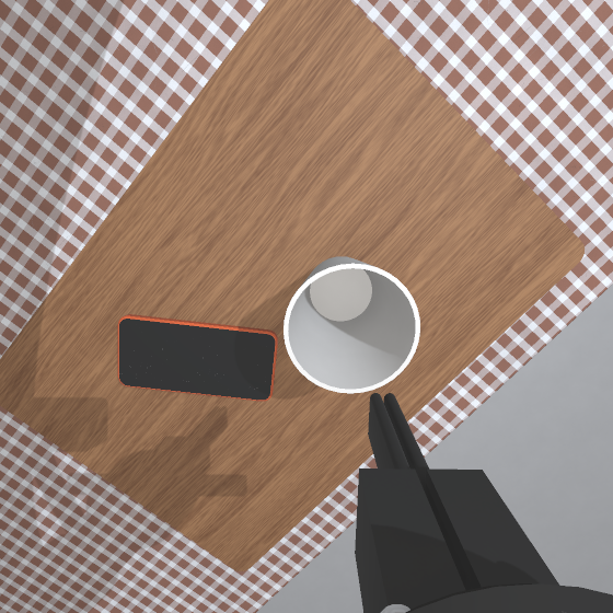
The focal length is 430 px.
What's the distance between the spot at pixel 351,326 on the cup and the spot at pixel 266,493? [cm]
20cm
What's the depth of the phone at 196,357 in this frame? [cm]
Looks like 38.9cm.
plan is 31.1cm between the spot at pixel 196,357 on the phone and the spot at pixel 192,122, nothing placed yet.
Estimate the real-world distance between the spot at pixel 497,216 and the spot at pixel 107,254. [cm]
33.3cm or so.
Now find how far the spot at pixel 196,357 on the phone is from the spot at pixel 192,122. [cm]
Roughly 19.8cm in a straight line.
